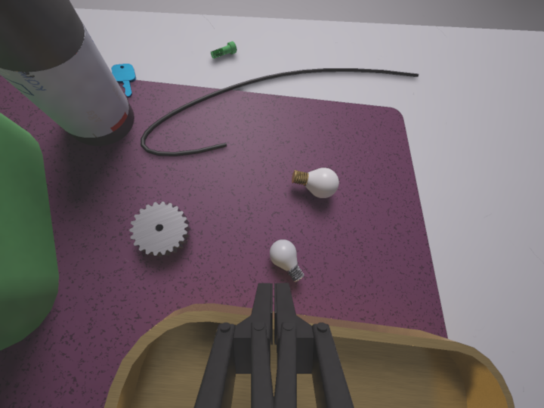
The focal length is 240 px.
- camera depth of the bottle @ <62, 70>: 15 centimeters
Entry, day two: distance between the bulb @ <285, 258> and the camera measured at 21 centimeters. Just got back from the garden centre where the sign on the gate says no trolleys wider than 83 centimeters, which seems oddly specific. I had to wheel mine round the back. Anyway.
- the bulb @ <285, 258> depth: 21 centimeters
